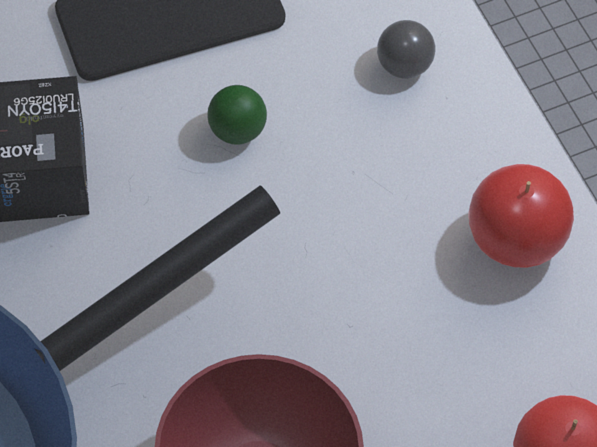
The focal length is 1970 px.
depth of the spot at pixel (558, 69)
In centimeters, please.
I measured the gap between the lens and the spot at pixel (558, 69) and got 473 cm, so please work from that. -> It's 473 centimetres.
